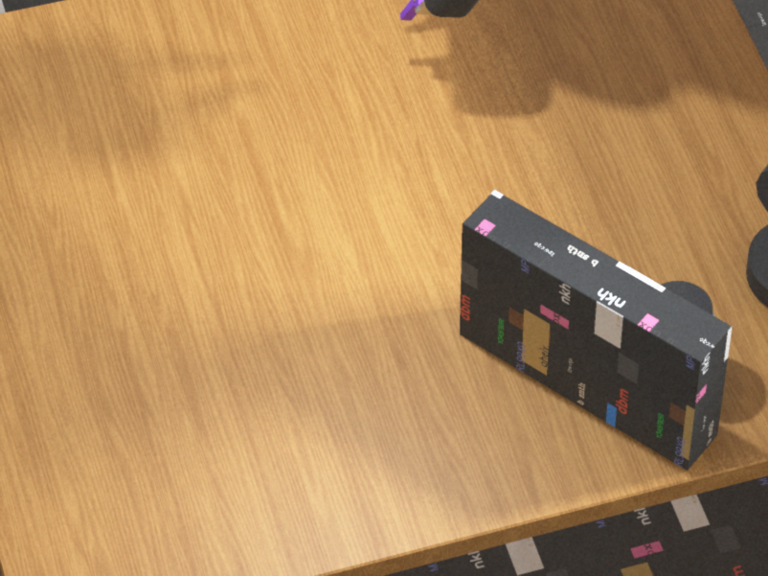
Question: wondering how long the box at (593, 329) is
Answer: 30 centimetres.

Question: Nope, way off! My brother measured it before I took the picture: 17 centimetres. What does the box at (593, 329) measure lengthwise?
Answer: It's 17 centimetres long.

